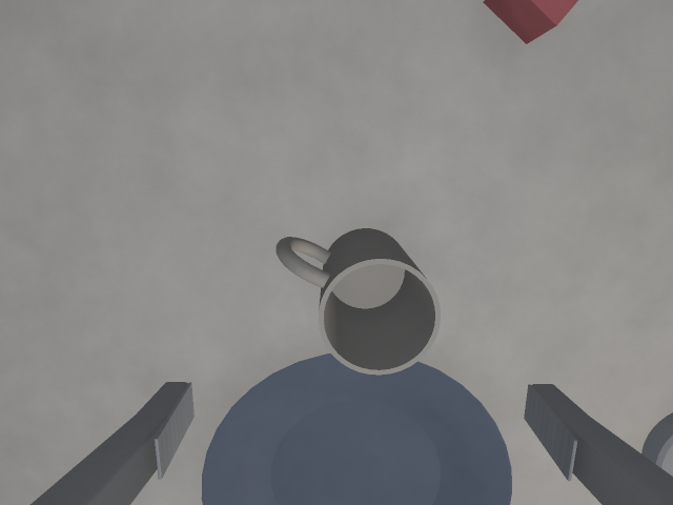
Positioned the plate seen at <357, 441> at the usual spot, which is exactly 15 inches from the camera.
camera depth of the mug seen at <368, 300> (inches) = 14
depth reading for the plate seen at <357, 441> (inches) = 15
